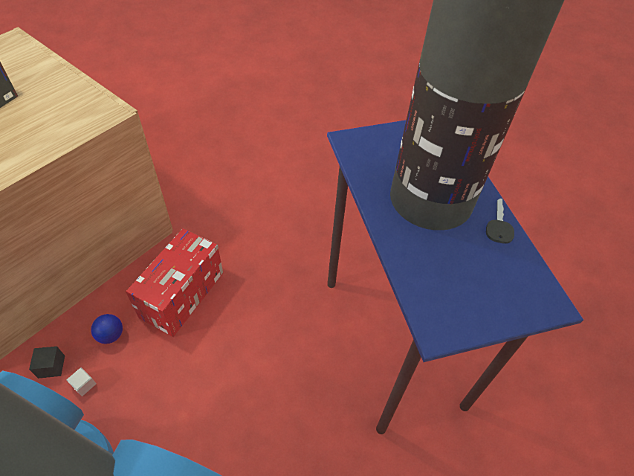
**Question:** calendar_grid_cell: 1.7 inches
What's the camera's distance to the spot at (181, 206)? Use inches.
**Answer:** 35.5 inches or so.

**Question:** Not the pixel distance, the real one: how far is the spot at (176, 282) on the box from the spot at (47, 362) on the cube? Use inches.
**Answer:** About 8 inches apart.

